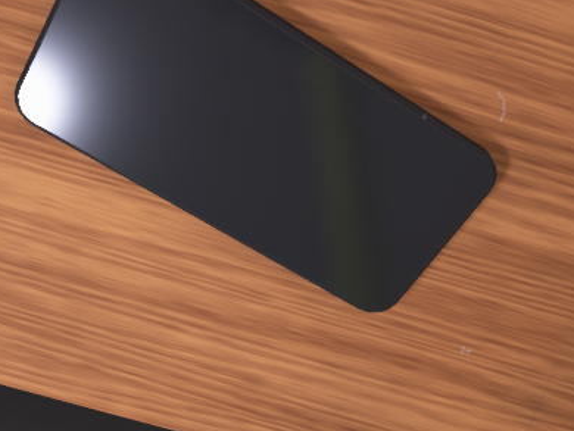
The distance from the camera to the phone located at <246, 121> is 9.7 inches.
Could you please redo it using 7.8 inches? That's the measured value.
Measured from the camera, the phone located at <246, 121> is 7.8 inches away.
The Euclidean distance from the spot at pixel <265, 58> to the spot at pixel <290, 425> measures 4.9 inches.
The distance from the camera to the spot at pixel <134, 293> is 9.1 inches.
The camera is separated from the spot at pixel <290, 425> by 9.9 inches.
